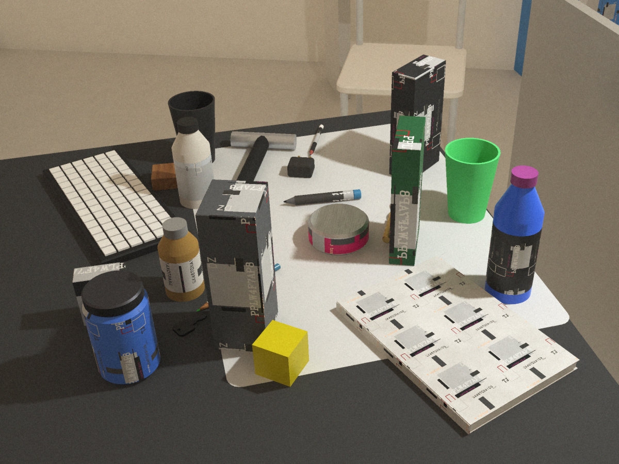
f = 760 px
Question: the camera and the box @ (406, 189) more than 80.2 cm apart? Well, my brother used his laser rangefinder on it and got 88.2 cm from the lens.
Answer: yep

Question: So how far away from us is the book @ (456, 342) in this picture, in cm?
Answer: 81.1 cm

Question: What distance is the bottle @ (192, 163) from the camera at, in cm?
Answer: 102.8 cm

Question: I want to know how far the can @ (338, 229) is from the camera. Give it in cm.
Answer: 95.9 cm

